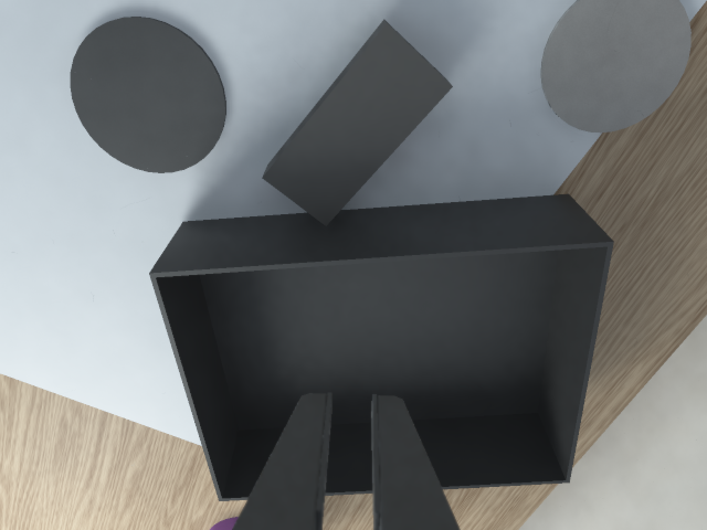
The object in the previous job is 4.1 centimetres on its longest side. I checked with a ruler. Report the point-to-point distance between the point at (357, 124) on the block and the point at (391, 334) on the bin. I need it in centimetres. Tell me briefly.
Around 18.4 centimetres.
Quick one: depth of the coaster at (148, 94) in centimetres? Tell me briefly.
Roughly 34.5 centimetres.
